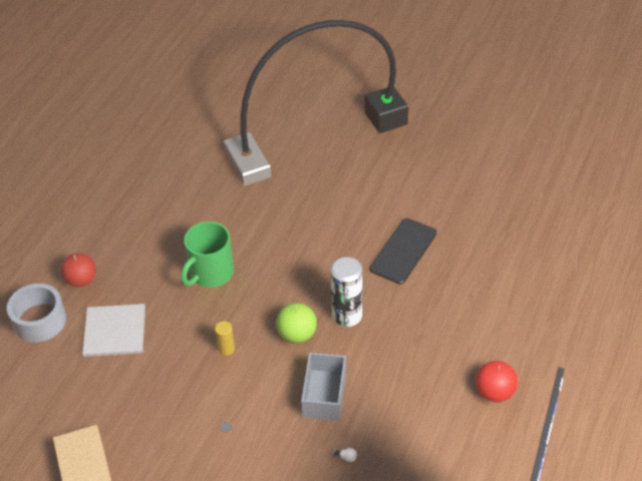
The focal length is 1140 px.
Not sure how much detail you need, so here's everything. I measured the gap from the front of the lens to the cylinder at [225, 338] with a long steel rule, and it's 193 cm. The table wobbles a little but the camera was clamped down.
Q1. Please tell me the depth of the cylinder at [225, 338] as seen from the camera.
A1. 193 cm

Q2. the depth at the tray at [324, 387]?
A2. ~192 cm

